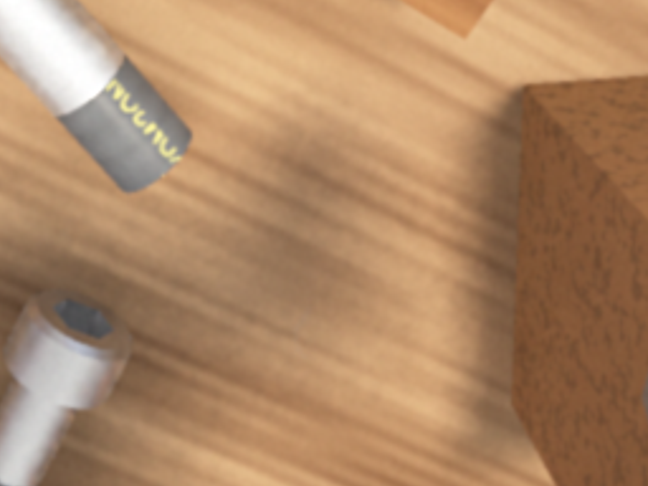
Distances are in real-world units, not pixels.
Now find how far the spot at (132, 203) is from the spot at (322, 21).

0.043 metres

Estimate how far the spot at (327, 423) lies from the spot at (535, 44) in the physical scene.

0.076 metres

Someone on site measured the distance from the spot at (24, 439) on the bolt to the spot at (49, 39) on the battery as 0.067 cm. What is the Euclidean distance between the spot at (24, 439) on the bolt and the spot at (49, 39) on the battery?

0.067 cm can't be right. It looks like about 0.067 metres.

